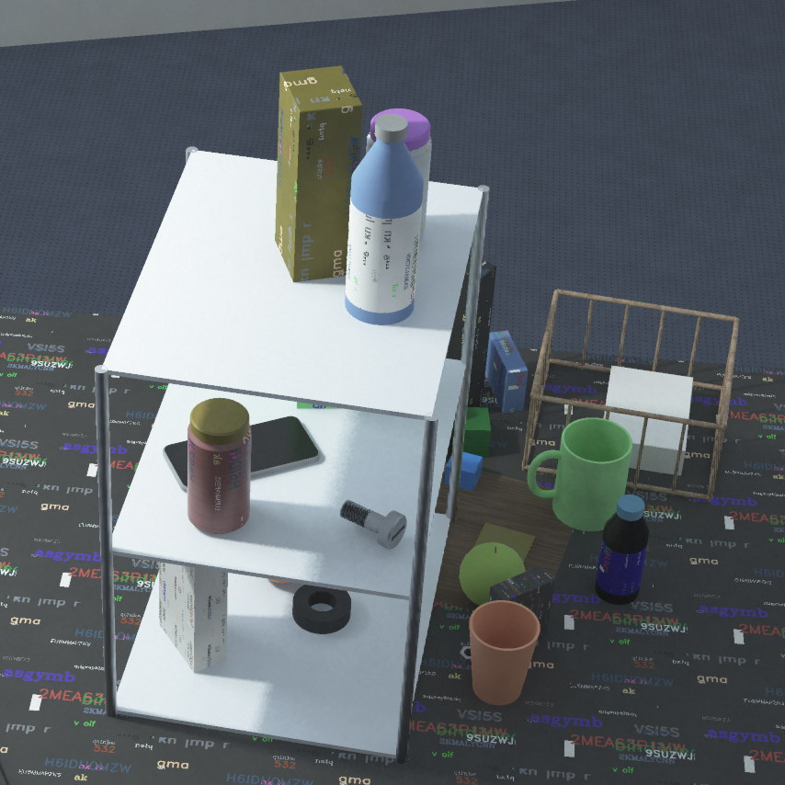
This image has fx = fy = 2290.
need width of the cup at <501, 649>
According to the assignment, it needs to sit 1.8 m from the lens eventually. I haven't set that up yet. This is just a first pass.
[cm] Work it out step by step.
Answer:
Distance ≈ 244.0 cm
Opposite edges: (471, 652), (532, 652)
Size in pixels = 532 - 471 = 61 px
Actual size = distance · size in pixels / focal length = 244.0 · 61 / 2290 = 6.5 cm
